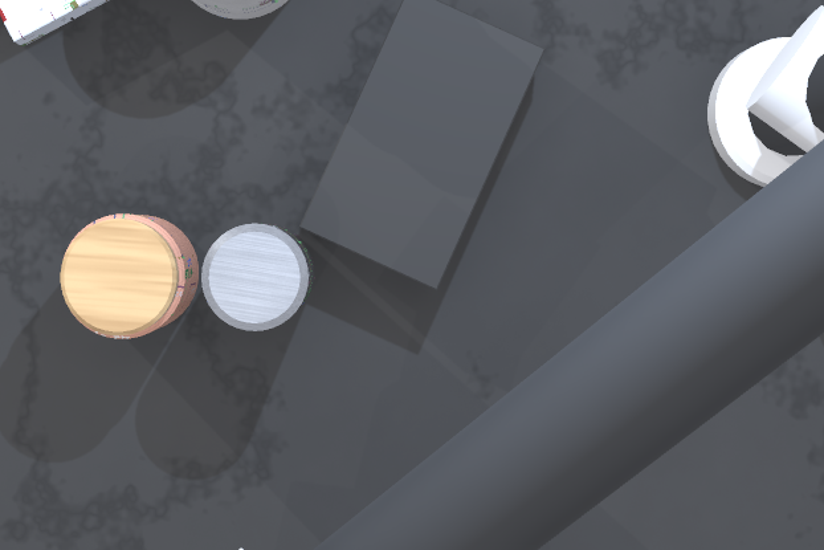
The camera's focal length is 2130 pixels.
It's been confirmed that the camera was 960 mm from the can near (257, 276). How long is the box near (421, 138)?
127 mm end to end.
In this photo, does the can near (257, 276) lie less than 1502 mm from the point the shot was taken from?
Yes
